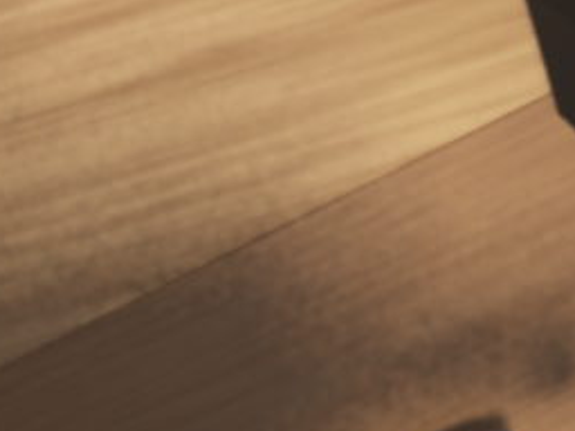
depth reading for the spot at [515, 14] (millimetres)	140
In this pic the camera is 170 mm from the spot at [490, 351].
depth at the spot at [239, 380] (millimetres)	162
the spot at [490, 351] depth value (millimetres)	170
